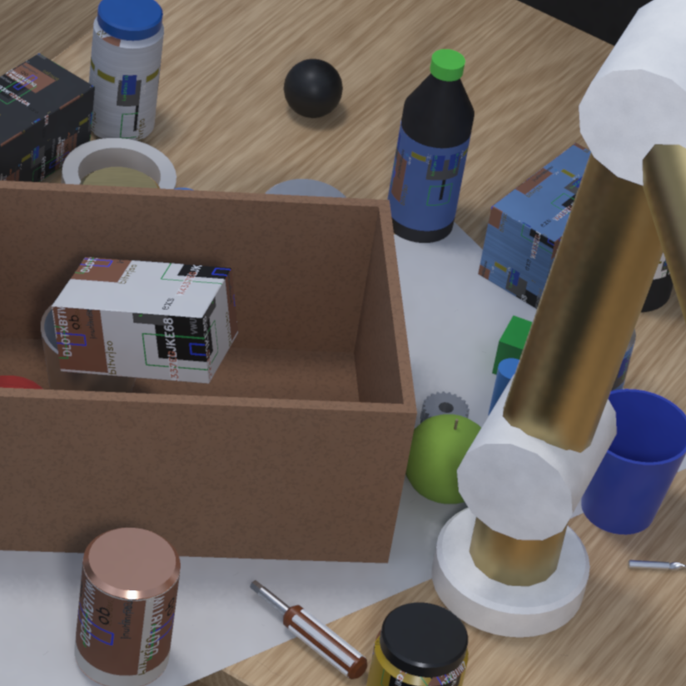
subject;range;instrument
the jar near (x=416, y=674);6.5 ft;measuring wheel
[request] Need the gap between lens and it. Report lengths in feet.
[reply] 6.5 ft
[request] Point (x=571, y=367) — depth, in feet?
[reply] 6.5 ft
